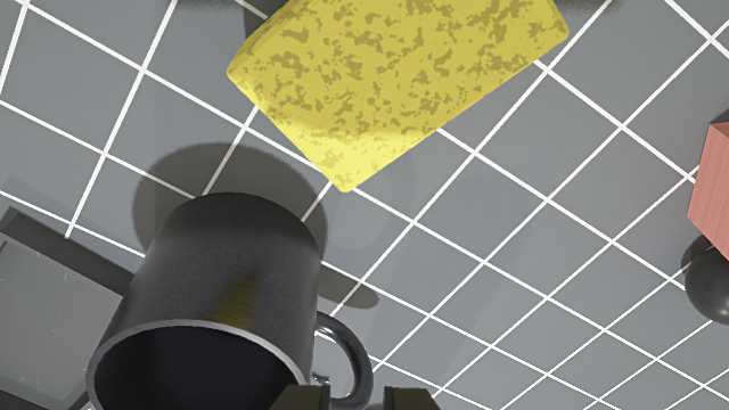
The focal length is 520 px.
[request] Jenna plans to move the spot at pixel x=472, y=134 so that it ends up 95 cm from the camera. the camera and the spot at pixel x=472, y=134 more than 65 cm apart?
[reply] No
